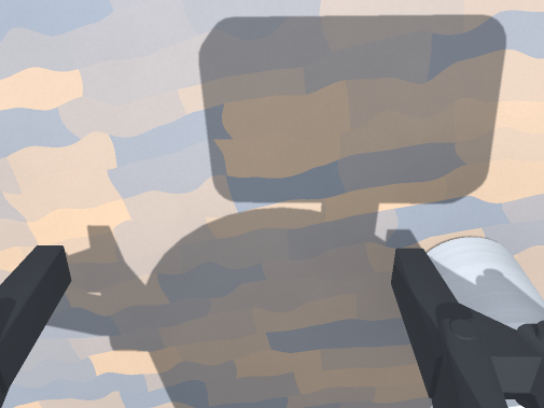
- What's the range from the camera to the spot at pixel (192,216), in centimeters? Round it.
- 14 cm.
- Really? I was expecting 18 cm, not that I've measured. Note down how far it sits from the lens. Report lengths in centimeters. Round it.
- 14 cm.
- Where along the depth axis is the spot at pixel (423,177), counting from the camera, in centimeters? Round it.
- 13 cm.
